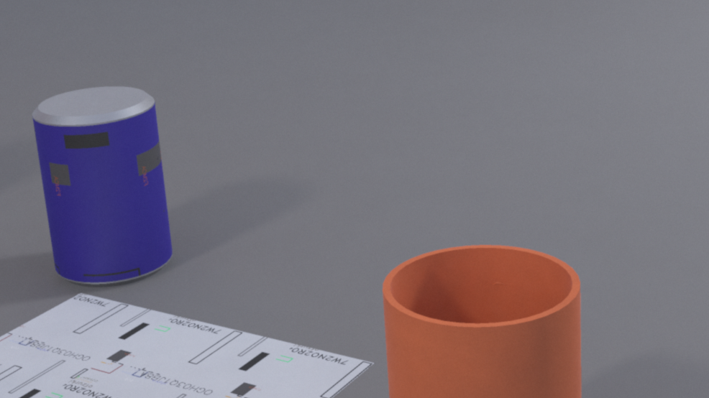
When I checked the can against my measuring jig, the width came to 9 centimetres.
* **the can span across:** 9 centimetres
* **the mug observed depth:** 58 centimetres
